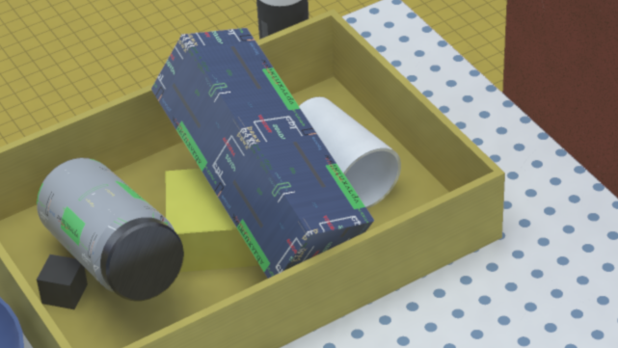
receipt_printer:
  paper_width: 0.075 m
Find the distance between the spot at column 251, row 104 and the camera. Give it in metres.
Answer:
1.4 m
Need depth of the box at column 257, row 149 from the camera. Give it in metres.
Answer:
1.3 m
